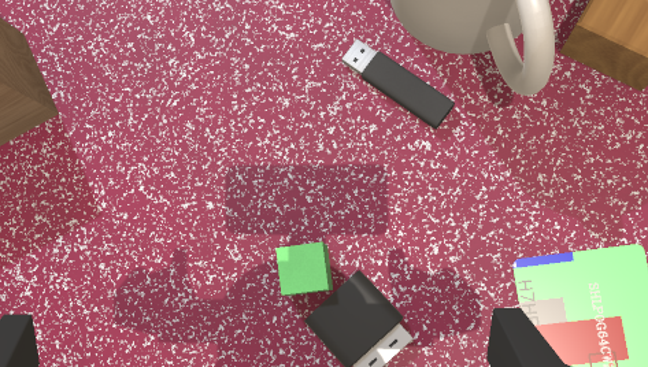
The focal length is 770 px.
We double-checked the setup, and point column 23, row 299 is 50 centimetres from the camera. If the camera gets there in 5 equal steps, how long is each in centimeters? 10
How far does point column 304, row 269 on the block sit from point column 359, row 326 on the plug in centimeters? 4.7
